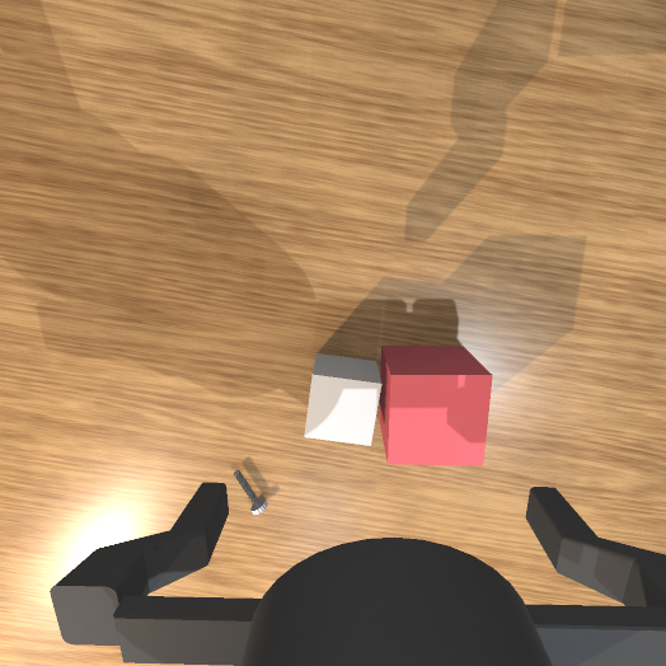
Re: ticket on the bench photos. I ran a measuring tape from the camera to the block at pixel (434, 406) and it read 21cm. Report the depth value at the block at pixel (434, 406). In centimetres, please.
21cm.
